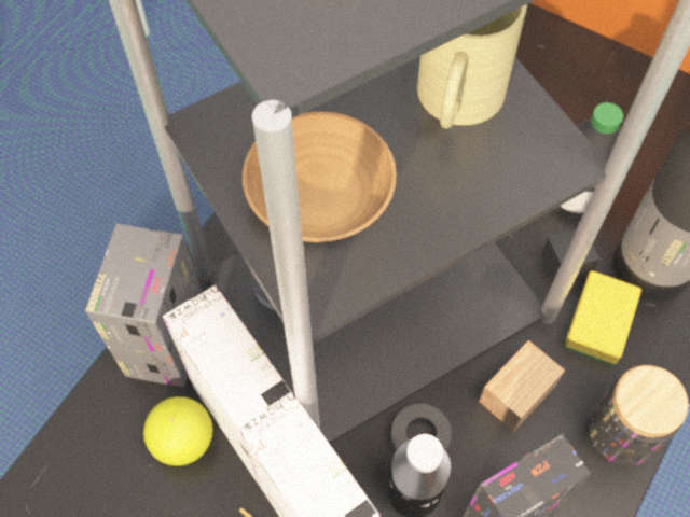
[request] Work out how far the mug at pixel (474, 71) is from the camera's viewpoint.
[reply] Roughly 72.4 cm.
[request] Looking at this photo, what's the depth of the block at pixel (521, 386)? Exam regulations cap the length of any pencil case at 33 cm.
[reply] Roughly 94.2 cm.
